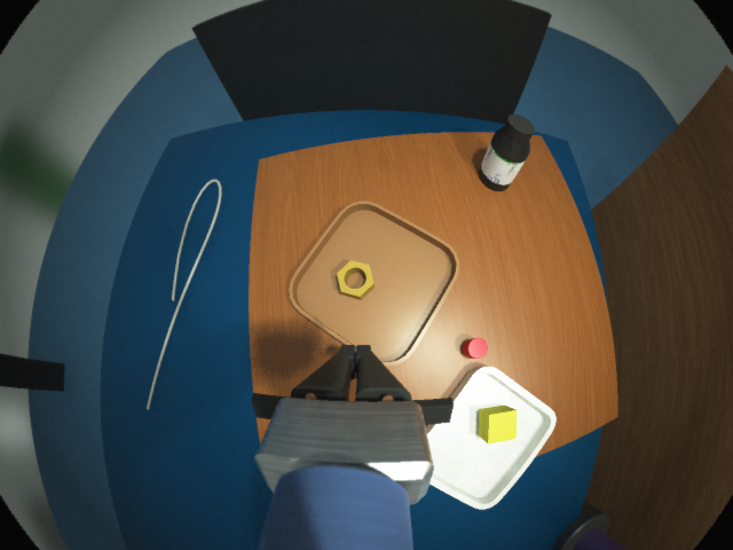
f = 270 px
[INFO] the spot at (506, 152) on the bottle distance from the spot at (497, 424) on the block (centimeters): 26.2
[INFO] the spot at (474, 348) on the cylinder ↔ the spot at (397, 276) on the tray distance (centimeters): 10.3
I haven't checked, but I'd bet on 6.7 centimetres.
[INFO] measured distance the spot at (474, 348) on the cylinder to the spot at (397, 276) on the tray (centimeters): 10.3
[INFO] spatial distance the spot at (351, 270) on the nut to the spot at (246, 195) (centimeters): 18.4
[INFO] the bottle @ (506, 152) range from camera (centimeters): 22.7
